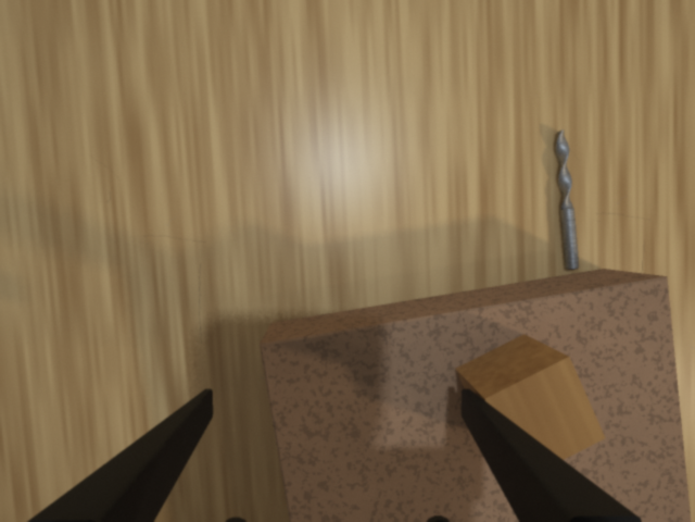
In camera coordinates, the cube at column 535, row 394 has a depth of 5.3 inches.
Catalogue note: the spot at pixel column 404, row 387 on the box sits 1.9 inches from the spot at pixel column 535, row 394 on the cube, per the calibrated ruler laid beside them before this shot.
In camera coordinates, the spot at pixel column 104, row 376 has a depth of 7.7 inches.
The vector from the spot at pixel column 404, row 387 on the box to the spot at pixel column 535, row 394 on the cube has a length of 1.9 inches.
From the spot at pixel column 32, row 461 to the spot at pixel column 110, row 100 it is 6.7 inches.
